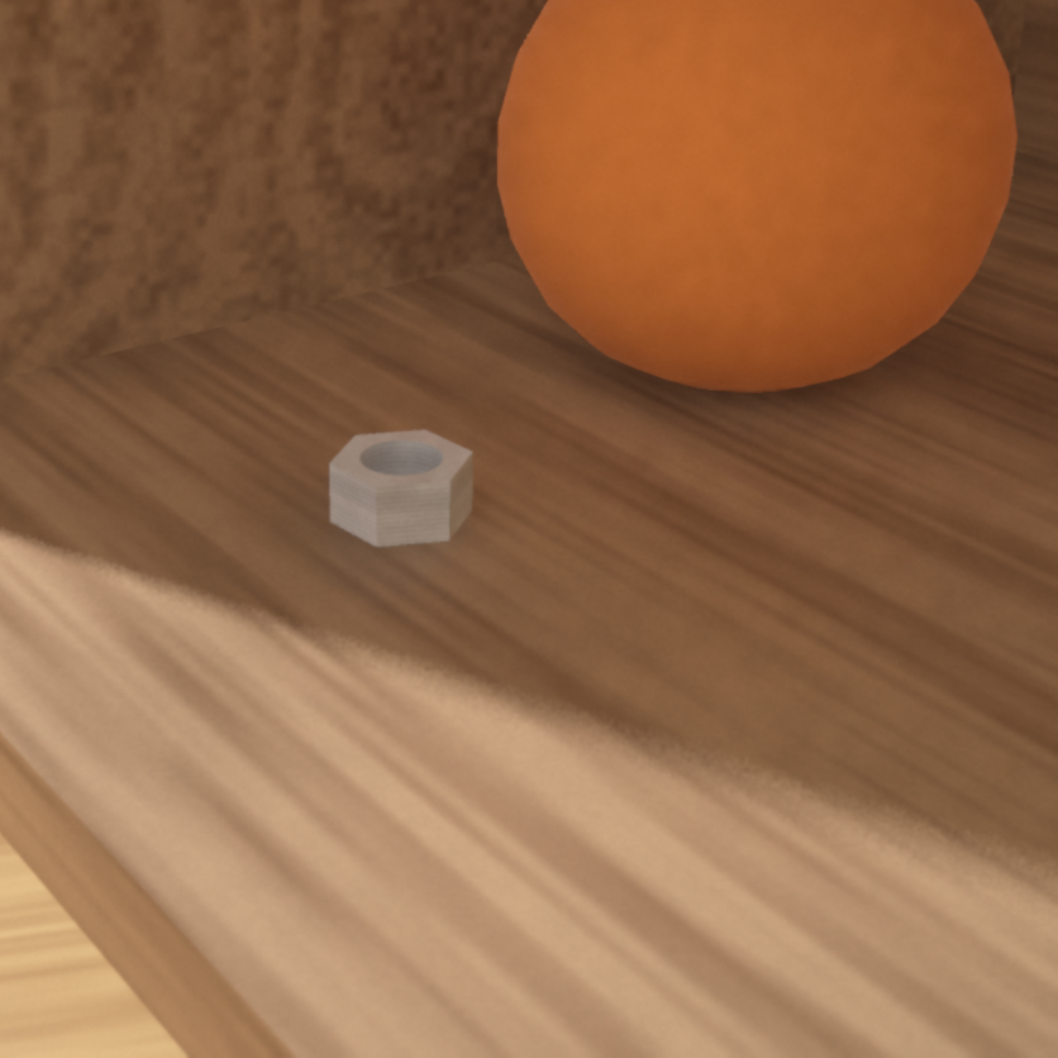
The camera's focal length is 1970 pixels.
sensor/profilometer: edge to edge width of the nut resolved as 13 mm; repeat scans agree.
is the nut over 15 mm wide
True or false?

false

